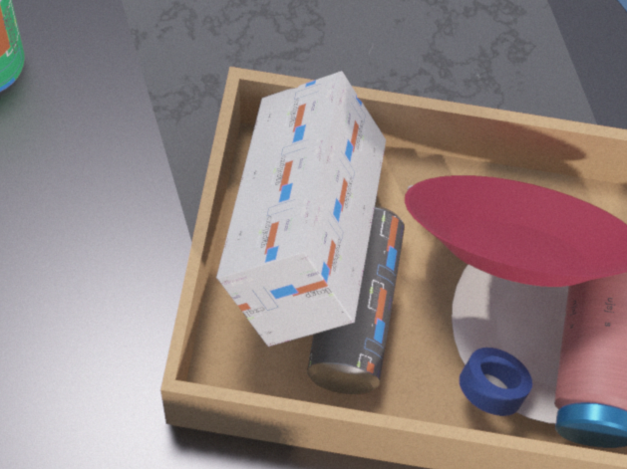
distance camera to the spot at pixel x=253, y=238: 1.31 metres.
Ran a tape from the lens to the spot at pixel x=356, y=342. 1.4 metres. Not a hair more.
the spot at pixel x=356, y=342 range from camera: 1.4 metres.
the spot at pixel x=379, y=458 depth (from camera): 1.42 metres.
